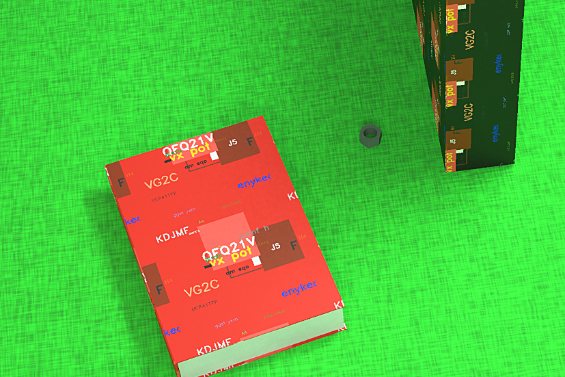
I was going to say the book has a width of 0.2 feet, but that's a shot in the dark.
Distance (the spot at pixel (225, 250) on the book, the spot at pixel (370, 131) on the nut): 0.6 feet.
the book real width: 0.4 feet.
